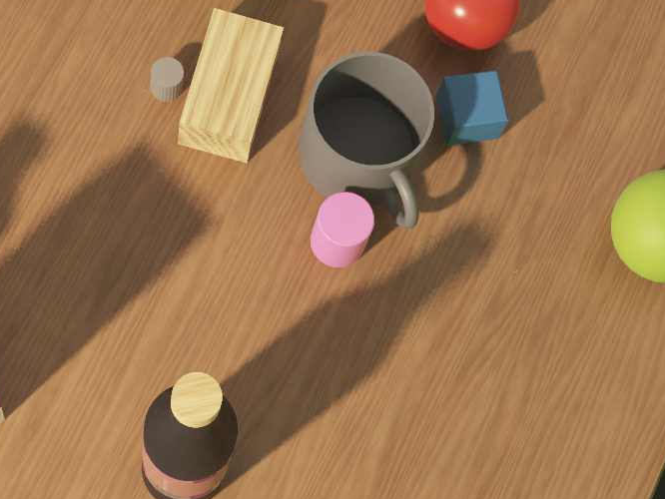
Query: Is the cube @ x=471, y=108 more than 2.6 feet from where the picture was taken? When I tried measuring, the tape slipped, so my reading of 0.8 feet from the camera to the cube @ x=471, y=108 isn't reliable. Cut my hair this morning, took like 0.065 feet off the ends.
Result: yes
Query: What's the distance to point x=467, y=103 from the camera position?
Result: Looks like 4.4 feet.
